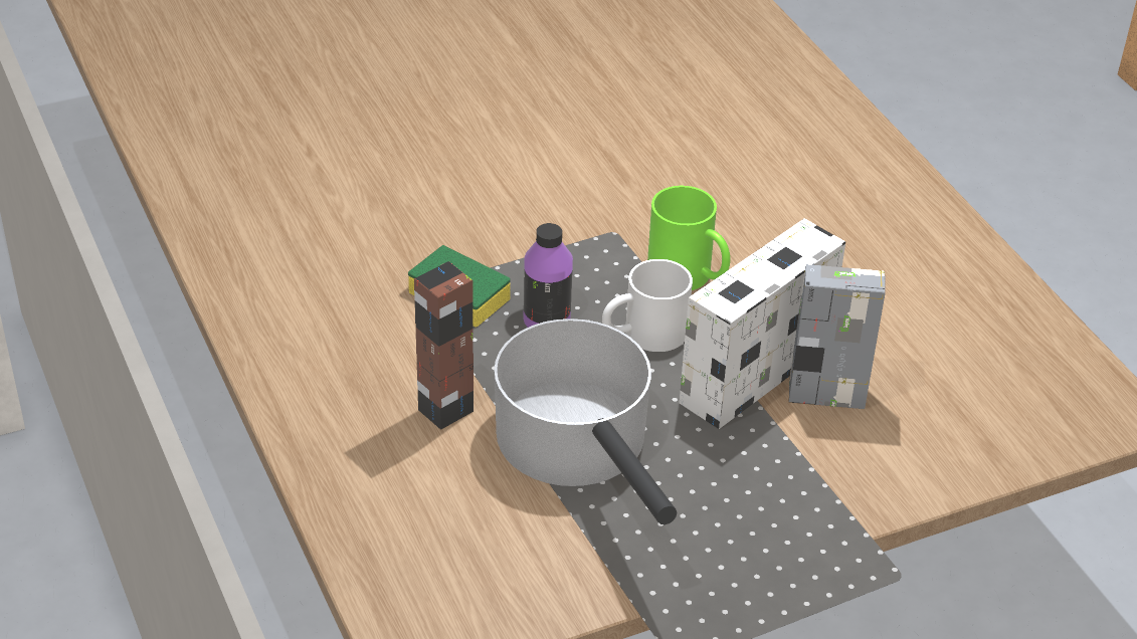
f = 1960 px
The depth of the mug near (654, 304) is 2.24m.
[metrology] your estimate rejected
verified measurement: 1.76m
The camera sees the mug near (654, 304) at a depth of 1.76m.
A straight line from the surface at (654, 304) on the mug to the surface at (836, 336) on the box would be 0.17m long.
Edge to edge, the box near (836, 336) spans 0.07m.
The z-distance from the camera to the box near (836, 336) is 1.7m.
